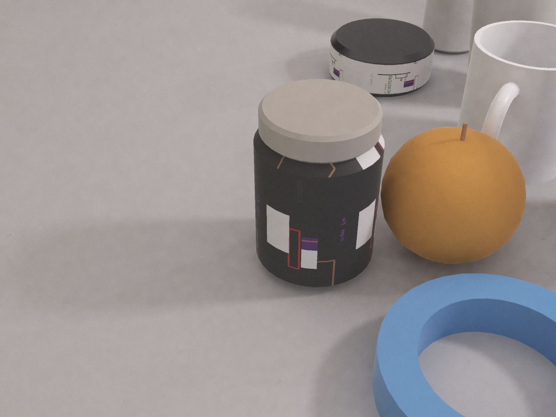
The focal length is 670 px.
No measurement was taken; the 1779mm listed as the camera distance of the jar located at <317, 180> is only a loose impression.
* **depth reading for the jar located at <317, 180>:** 318mm
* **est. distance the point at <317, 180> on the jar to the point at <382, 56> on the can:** 236mm
